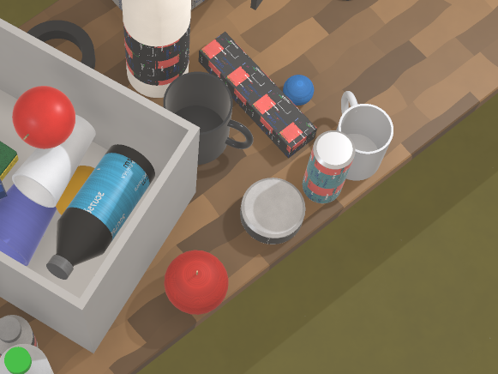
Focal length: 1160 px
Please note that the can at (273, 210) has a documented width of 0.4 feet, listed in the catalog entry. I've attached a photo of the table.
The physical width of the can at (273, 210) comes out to 0.4 feet.
